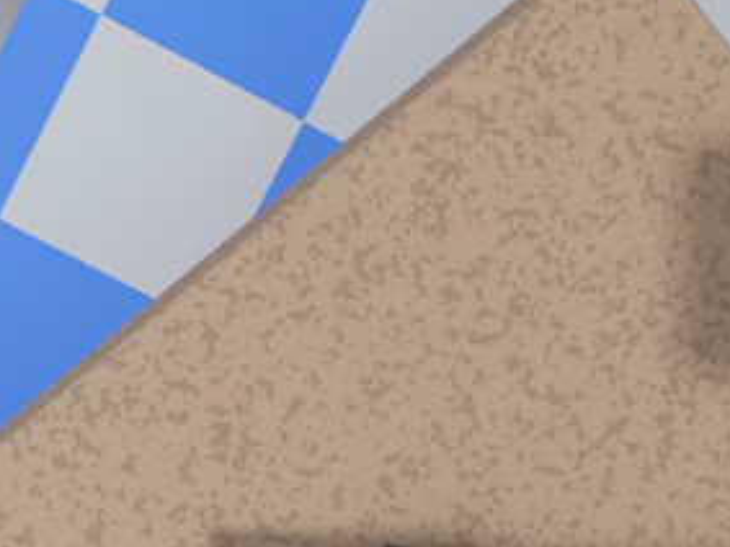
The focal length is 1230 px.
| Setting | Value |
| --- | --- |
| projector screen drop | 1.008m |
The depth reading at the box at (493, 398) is 0.217m.
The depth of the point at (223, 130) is 0.236m.
